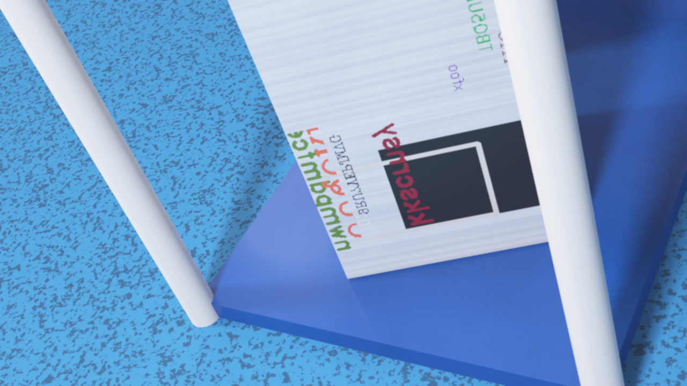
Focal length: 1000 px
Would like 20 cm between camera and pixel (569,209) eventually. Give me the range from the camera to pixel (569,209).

23.5 cm

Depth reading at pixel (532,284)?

33 cm

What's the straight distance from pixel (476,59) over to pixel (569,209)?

7.2 cm

